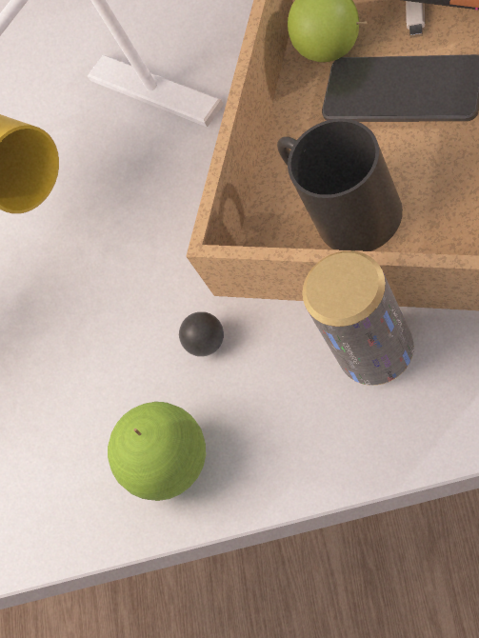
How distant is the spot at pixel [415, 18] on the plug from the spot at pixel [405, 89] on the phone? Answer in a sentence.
My estimate is 8.3 centimeters.
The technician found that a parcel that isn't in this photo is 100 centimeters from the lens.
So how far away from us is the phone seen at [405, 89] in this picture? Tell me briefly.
Depth: 117.9 centimeters.
